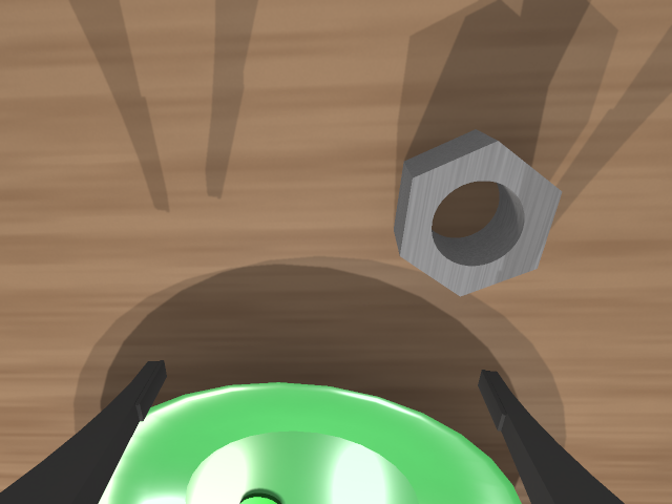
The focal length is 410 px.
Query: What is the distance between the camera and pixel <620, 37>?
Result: About 10.7 centimeters from the camera.
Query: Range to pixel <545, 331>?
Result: It's roughly 14.6 centimeters from the lens.
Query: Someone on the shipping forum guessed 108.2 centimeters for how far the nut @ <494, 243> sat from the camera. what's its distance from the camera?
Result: Depth: 12 centimeters.
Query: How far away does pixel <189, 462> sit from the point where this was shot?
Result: Maybe 17.3 centimeters.
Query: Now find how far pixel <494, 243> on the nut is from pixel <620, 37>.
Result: About 6.2 centimeters apart.
